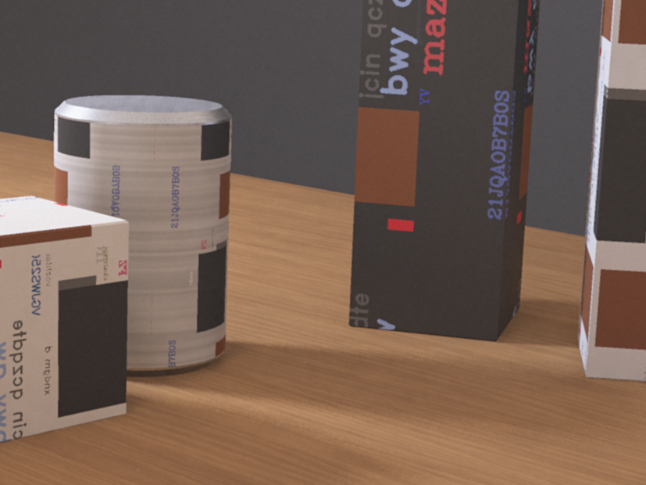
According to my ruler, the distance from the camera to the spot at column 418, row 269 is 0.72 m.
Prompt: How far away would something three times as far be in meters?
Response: 2.16 m

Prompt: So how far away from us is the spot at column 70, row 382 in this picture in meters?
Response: About 0.565 m

